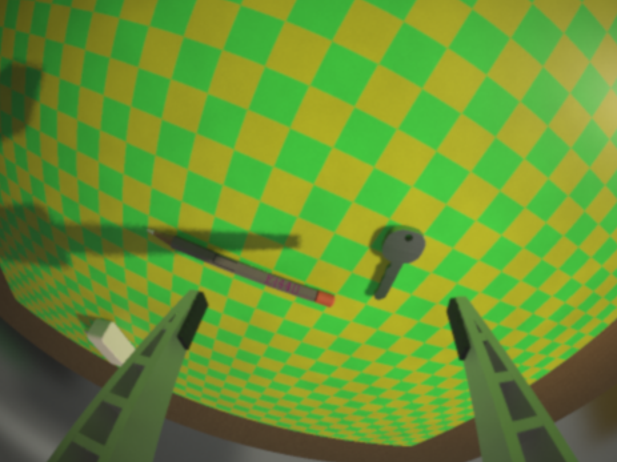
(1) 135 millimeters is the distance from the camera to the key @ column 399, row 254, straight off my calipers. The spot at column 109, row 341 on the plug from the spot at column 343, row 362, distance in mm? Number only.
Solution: 196
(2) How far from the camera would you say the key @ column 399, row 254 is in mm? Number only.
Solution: 135
